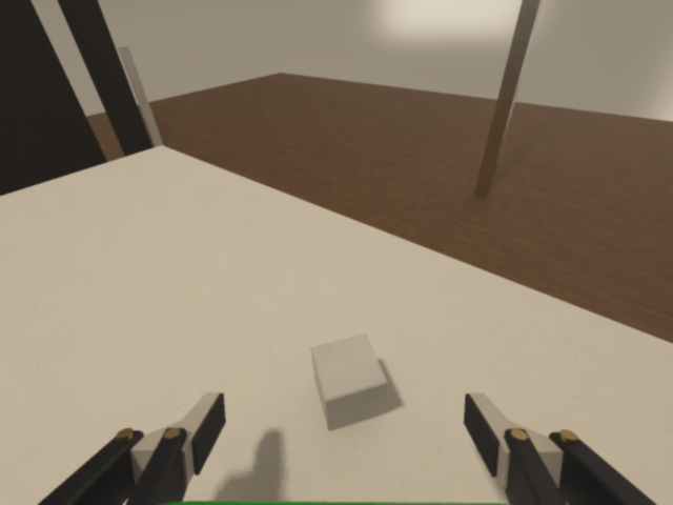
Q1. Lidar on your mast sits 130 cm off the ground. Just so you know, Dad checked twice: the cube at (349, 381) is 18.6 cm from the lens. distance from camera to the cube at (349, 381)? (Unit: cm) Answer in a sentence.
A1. You said it's 18.6 cm.

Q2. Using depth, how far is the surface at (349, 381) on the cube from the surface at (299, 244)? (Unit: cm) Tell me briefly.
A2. Straight line: 19.1 cm.

